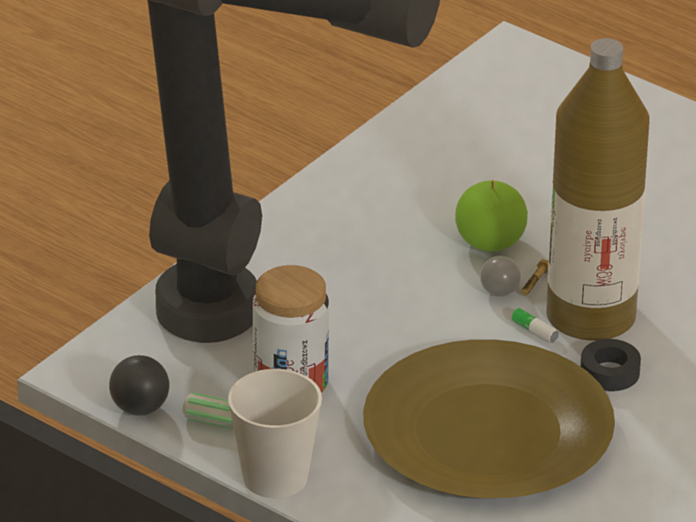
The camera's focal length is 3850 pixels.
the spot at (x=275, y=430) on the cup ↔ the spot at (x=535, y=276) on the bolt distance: 1.4 ft
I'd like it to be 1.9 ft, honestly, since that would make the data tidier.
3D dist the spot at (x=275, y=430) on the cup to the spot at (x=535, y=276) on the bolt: 1.4 ft
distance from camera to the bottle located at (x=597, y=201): 11.9 ft
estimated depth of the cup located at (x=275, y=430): 11.4 ft
